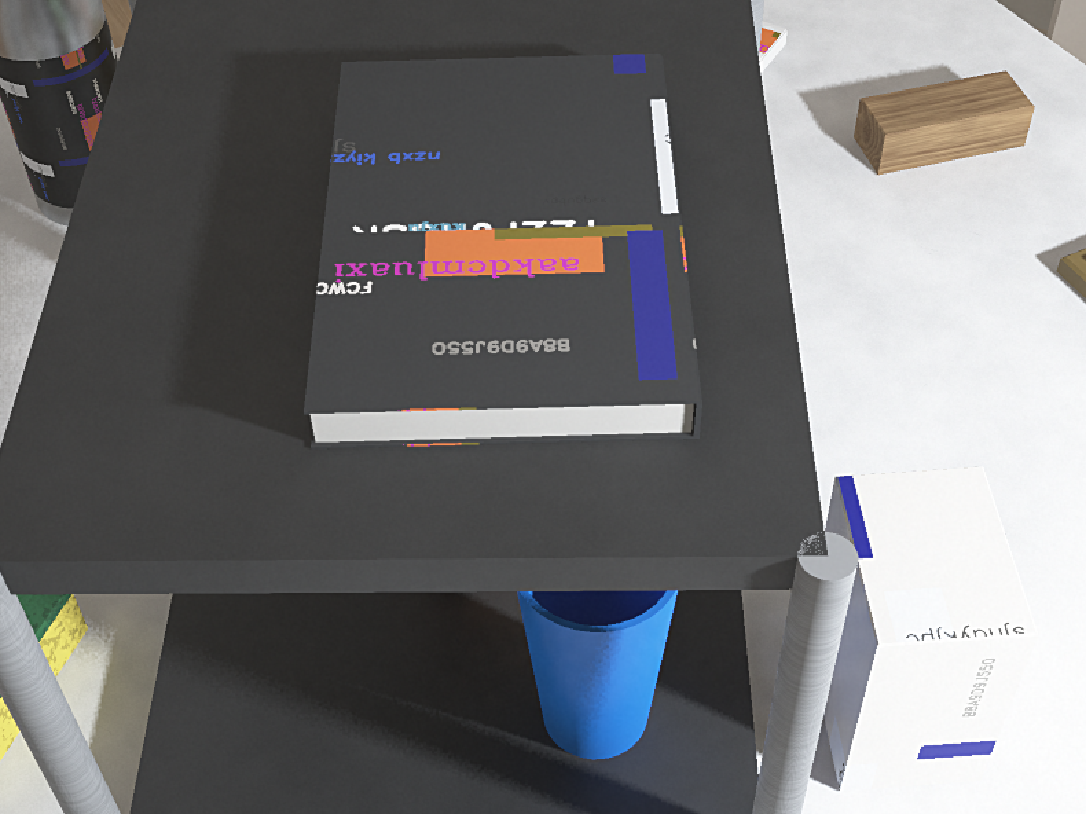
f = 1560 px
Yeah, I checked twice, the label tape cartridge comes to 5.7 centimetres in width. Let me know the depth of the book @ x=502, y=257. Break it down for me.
Physical span: about 12.7 cm
Edges: (320, 255), (683, 245)
Apparent span = sqrt((683 - 320)^2 + (255 - 245)^2) = 363 px
Distance = focal length * physical span / apparent span = 1560 * 12.7 / 363 = 54.6 cm
